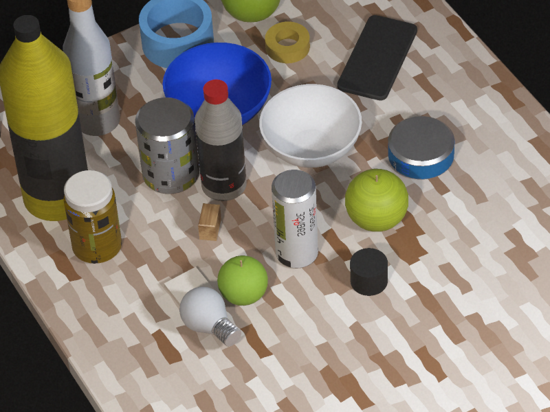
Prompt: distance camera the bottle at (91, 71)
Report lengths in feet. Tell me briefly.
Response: Depth: 9 feet.

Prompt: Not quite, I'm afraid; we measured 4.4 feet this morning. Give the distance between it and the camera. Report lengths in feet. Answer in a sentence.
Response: The camera is 4.4 feet from the bottle at (91, 71).

